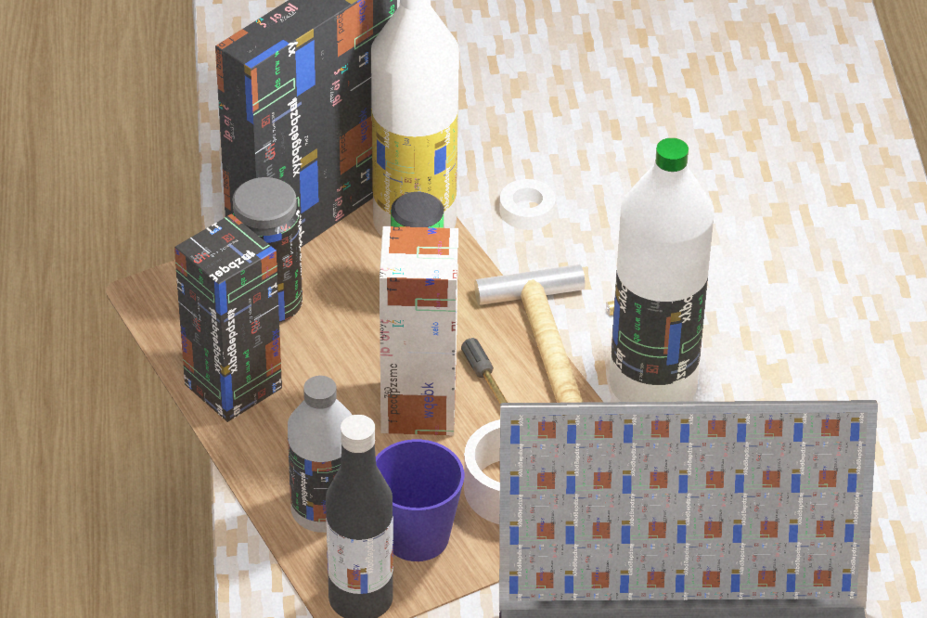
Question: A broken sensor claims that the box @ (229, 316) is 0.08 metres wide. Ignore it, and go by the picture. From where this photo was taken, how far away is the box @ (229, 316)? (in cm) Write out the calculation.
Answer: Physical size ≈ 9.6 cm
Edge pixels: (180, 321), (278, 314)
Size in the image = √((278 - 180)² + (321 - 314)²) = 98 px
Focal length ≈ 2920 px
Depth = focal length · physical size / size in the image = 2920 · 9.6 / 98 = 286.0 cm
